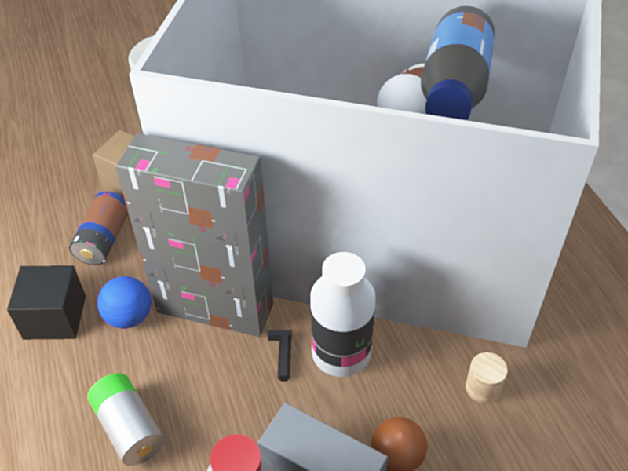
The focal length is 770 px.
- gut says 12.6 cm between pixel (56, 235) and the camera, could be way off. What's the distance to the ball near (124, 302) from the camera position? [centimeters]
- Roughly 61.4 cm.
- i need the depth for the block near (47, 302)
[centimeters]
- Roughly 60.8 cm from the viewpoint.
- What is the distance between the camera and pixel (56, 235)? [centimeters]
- Maybe 71.1 cm.
